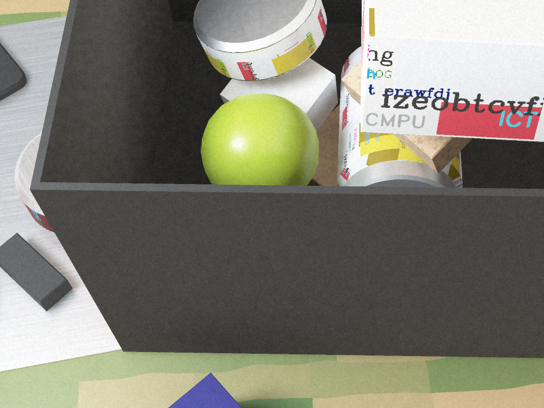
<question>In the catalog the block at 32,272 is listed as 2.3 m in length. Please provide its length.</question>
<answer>Roughly 2.3 inches. The 2.3 m figure must have the wrong number or unit.</answer>
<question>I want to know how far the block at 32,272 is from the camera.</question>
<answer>25 inches.</answer>
